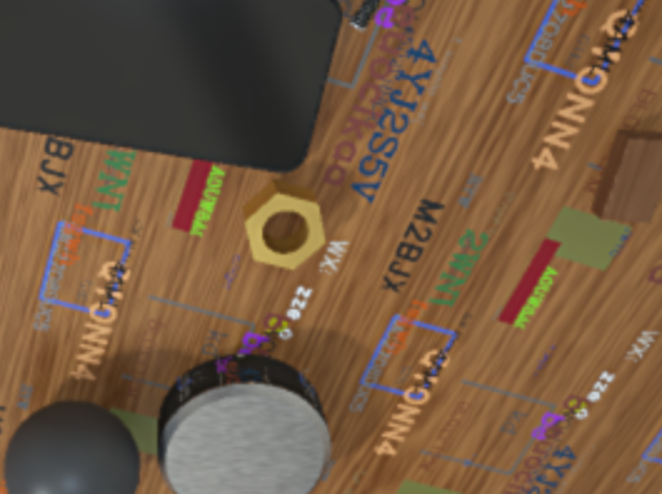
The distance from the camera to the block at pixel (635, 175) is 419 mm.
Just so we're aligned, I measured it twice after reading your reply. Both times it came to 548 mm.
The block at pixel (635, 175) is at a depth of 548 mm.
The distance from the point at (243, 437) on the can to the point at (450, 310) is 154 mm.
